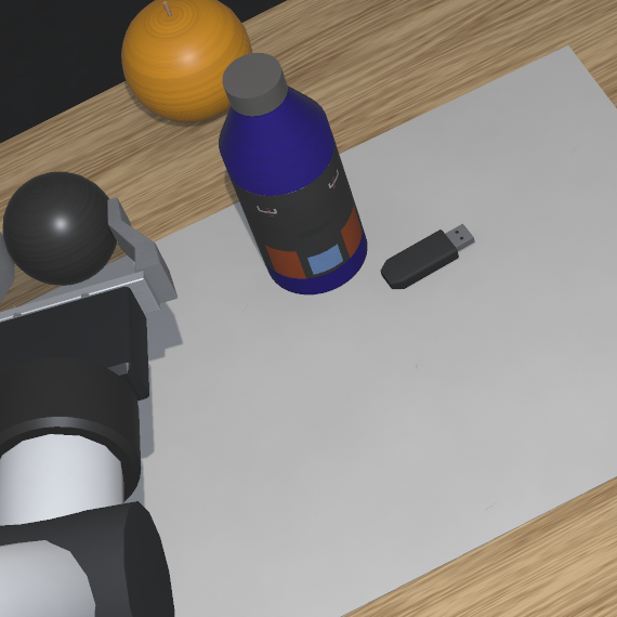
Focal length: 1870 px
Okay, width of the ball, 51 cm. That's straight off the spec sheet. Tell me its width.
About 51mm, going by the photo. Is 51 cm a typo?
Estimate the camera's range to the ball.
905mm.
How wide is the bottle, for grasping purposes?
56mm.
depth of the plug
1009mm.
